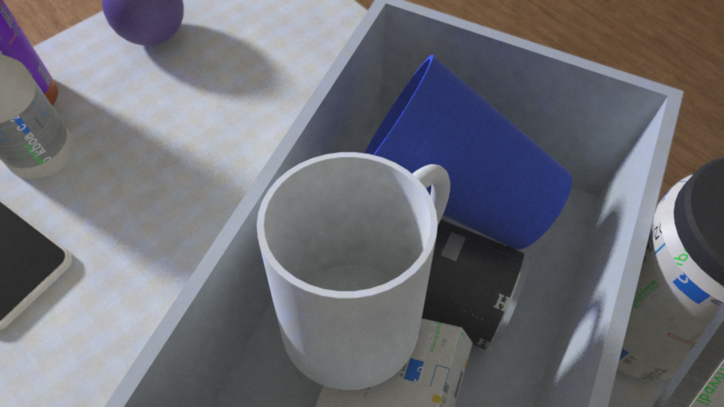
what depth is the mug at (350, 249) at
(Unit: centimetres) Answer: ~34 cm
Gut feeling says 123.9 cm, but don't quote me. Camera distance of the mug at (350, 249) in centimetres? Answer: ~34 cm
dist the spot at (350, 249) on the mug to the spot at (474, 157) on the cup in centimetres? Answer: ~8.8 cm
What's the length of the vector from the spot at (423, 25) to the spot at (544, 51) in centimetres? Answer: ~8 cm
